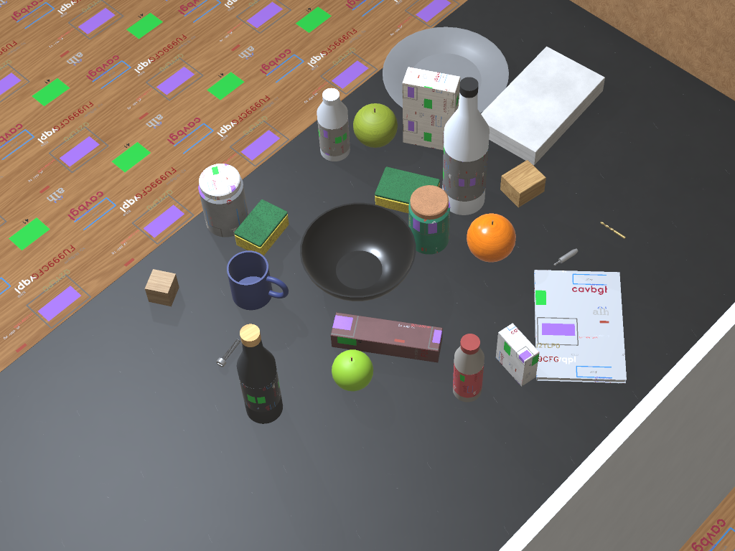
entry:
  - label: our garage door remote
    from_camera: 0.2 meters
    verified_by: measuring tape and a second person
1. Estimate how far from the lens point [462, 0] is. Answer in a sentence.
Seen from the camera, point [462, 0] lies at a depth of 3.68 meters.
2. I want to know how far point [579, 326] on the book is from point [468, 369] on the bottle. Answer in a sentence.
Between point [579, 326] on the book and point [468, 369] on the bottle, the distance is 0.25 meters.
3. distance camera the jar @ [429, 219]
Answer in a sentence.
In camera coordinates, the jar @ [429, 219] has a depth of 2.23 meters.
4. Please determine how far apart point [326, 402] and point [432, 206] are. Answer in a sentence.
Point [326, 402] and point [432, 206] are 0.37 meters apart.
